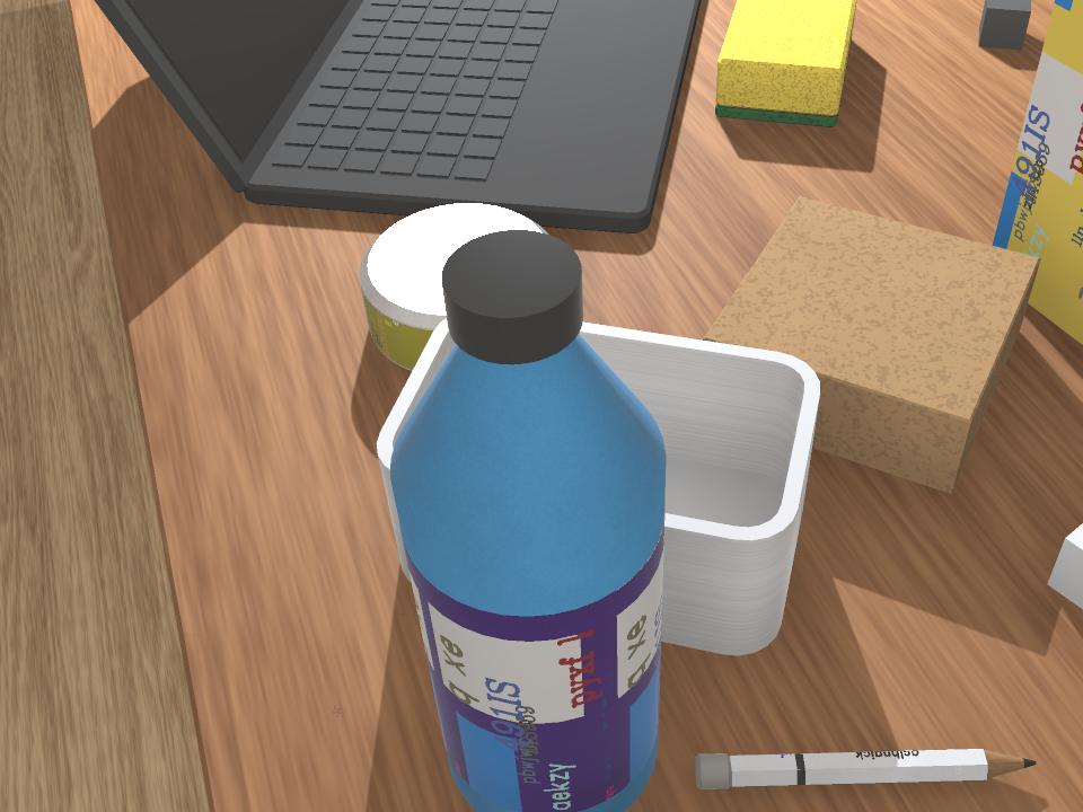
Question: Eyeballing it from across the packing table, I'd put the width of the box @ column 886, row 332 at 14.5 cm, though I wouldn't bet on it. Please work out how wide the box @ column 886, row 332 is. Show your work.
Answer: Depth ~ 47.2 cm
Opposite edges: (738, 288), (998, 377)
Apparent size = sqrt((998 - 738)**2 + (377 - 288)**2) = 275 px
Focal length ~ 1230 px
Real size = depth * apparent size / focal length = 47.2 * 275 / 1230 = 10.6 cm
